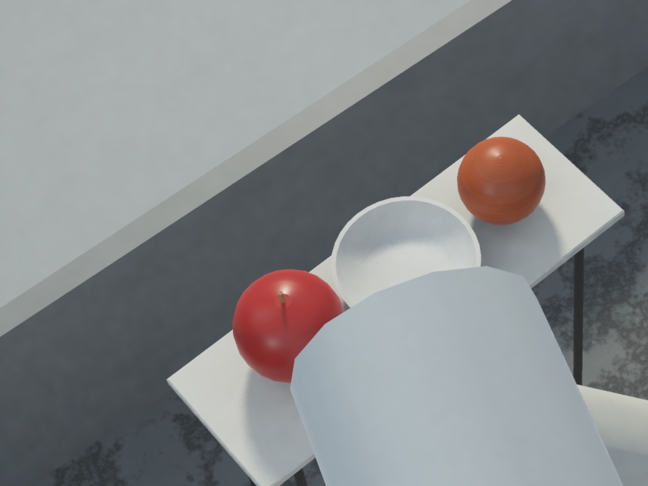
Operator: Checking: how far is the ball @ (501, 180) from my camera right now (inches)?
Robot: 47.8 inches
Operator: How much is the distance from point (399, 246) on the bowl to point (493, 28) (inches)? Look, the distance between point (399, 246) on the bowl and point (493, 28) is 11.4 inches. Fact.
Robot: 11.4 inches
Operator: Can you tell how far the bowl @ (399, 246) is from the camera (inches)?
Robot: 50.4 inches
